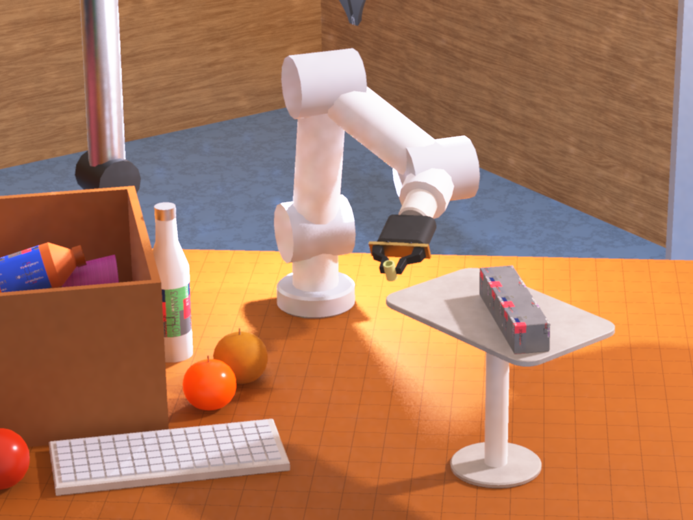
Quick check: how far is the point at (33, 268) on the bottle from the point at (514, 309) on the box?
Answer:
The Euclidean distance from the point at (33, 268) on the bottle to the point at (514, 309) on the box measures 2.5 ft.
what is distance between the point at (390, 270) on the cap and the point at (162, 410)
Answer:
Between the point at (390, 270) on the cap and the point at (162, 410), the distance is 1.2 ft.
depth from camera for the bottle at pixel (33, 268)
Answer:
Relative to the camera, the bottle at pixel (33, 268) sits at a depth of 9.3 ft.
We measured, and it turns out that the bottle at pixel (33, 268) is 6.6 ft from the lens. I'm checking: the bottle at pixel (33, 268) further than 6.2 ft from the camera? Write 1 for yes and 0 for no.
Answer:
1
